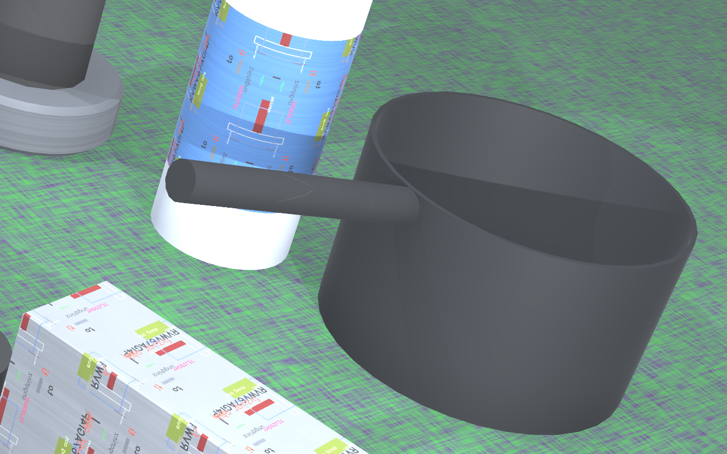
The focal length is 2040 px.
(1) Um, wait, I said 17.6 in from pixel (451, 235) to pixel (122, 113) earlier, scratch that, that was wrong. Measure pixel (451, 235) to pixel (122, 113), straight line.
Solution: approx. 13.2 in
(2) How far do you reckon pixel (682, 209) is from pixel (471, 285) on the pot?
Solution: approx. 6.8 in
